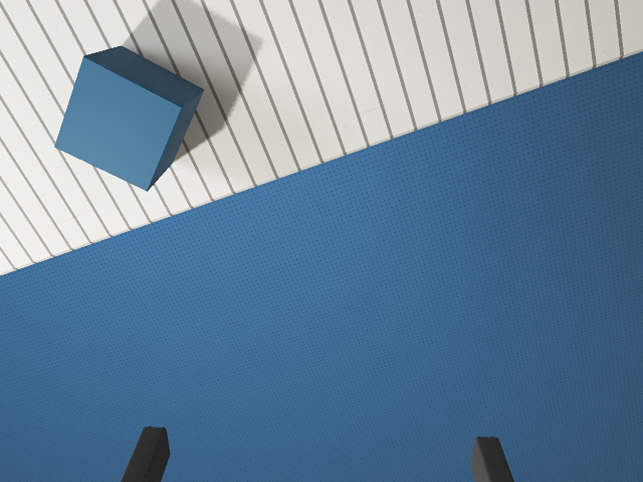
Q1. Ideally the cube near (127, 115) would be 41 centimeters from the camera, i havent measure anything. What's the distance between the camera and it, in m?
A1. 0.245 meters

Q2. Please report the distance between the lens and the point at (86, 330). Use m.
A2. 1.322 meters

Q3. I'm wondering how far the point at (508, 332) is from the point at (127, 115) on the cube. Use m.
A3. 1.236 meters

